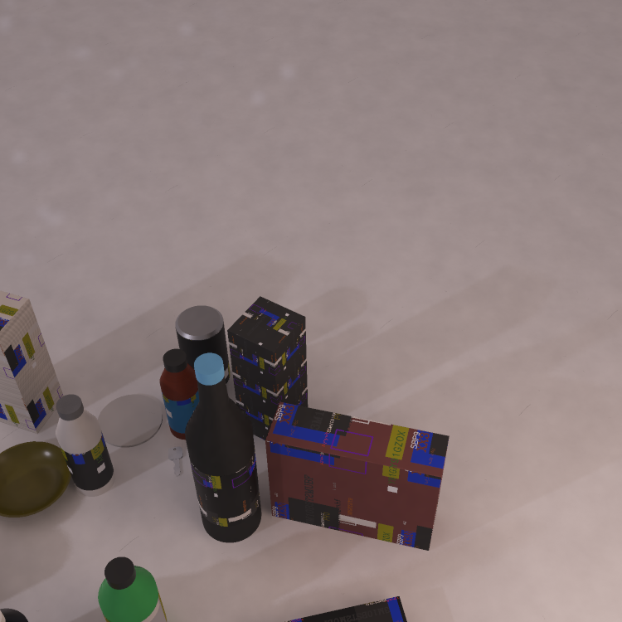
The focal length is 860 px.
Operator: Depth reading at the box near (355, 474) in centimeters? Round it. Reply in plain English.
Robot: I'd estimate 99 cm.
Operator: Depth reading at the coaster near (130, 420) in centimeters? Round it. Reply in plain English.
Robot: Roughly 121 cm.
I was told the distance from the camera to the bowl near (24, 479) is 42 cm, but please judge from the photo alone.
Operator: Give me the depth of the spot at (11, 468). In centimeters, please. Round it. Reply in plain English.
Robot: 116 cm or so.
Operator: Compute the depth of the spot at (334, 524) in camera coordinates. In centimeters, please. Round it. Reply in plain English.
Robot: It's about 108 cm away.
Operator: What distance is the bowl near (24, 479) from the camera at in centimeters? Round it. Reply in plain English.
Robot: I'd estimate 115 cm.
